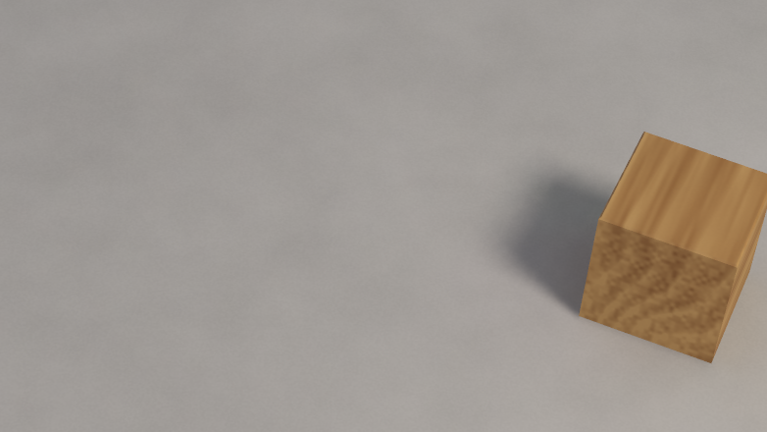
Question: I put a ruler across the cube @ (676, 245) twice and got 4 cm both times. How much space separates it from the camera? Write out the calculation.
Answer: Physical span ~ 4.0 cm (your figure)
Edges: (600, 218), (748, 271)
Span in pixels = sqrt((748 - 600)**2 + (271 - 218)**2) = 157 px
Focal length ~ 2040 px
Depth = focal length * physical span / span in pixels = 2040 * 4.0 / 157 = 52.0 cm
